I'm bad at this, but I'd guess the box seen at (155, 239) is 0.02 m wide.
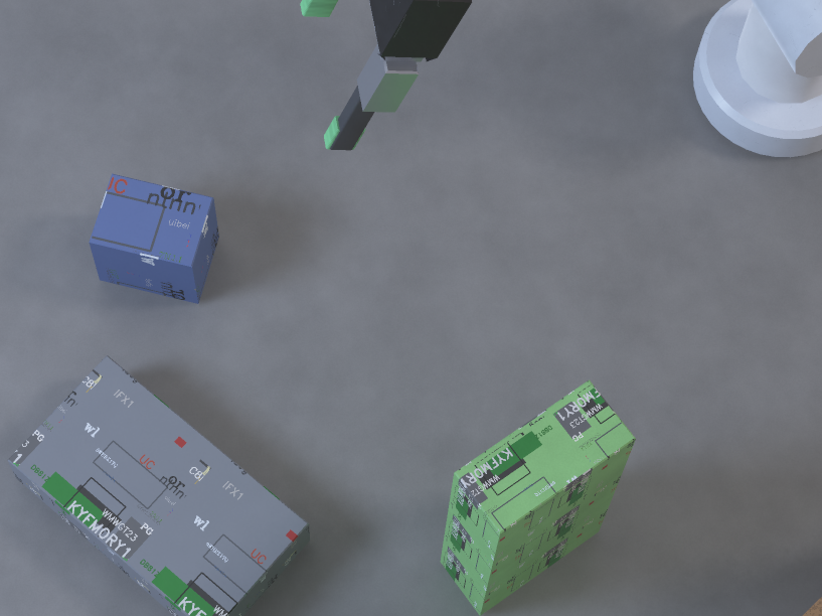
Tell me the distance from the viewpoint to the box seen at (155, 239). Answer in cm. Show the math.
Physical size ≈ 7.8 cm
Edge pixels: (95, 224), (214, 252)
Apparent size = √((214 − 95)² + (252 − 224)²) = 122 px
Focal length ≈ 2130 px
Distance from the camera = focal length × physical size / apparent size = 2130 × 7.8 / 122 = 136.2 cm
